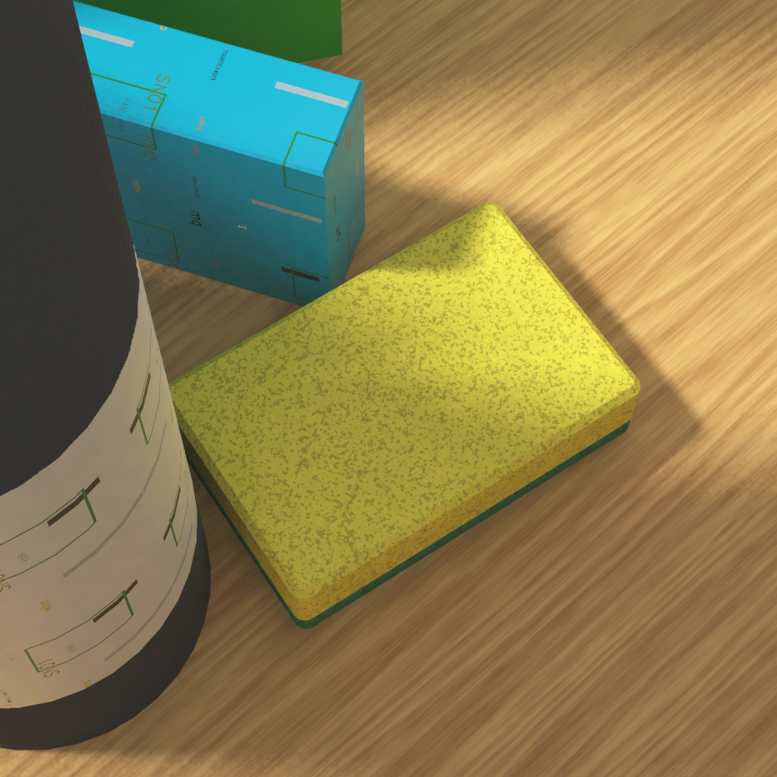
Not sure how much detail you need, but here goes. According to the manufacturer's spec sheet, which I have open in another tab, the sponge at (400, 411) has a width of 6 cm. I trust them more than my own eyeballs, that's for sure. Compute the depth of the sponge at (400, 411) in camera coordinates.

37 cm

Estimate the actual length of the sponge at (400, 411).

9 cm

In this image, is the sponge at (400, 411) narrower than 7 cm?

yes

